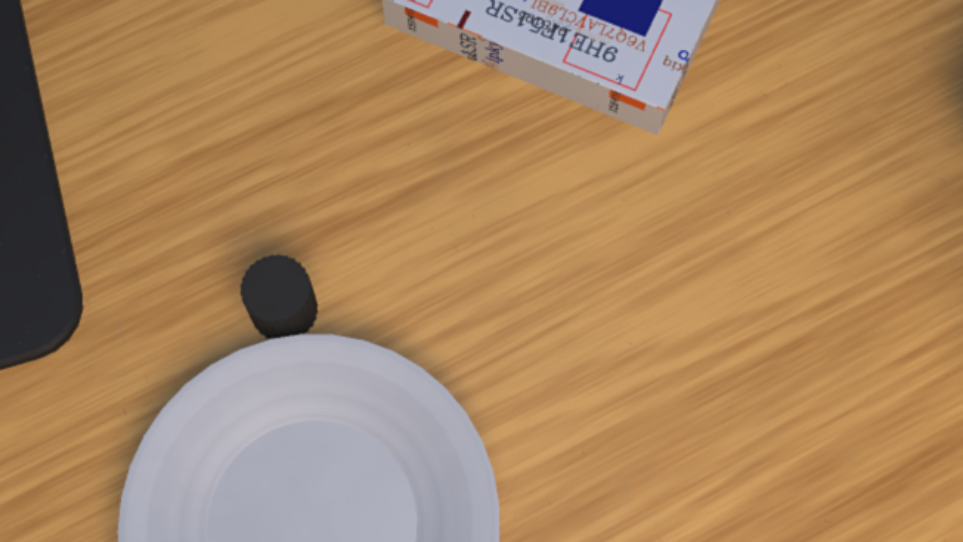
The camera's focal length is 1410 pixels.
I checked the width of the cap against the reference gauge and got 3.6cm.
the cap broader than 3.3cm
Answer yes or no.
yes

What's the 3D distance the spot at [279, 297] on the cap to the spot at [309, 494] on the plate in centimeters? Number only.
10.4

